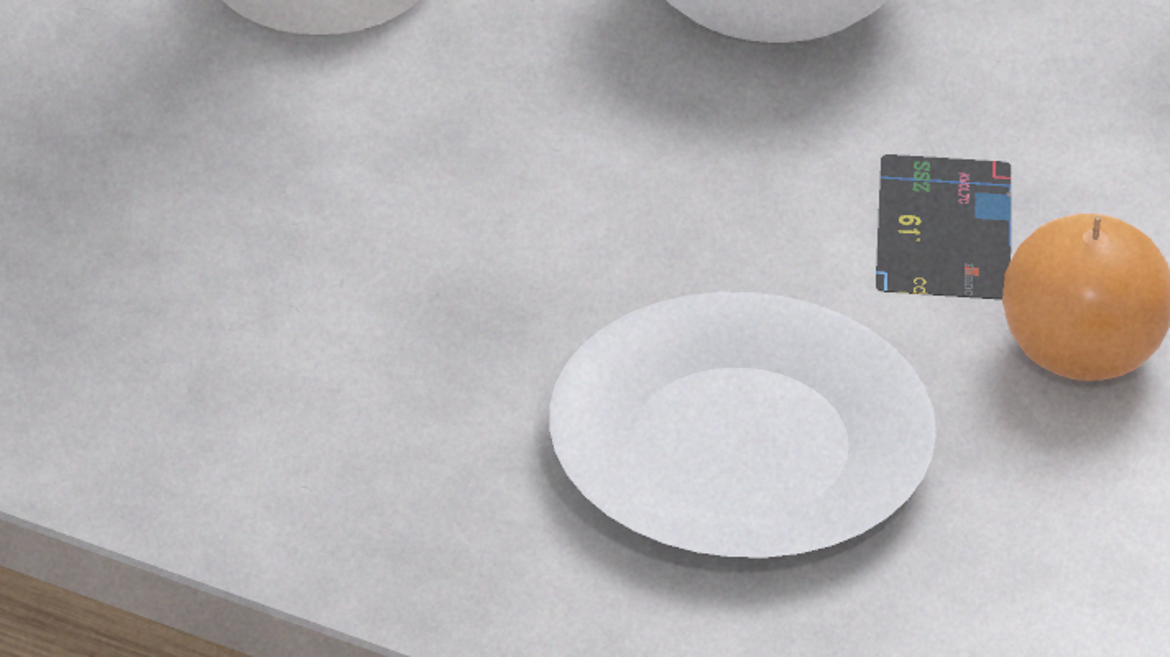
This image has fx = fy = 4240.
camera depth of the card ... 174 cm
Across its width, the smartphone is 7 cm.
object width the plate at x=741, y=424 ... 15 cm
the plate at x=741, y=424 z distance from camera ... 164 cm
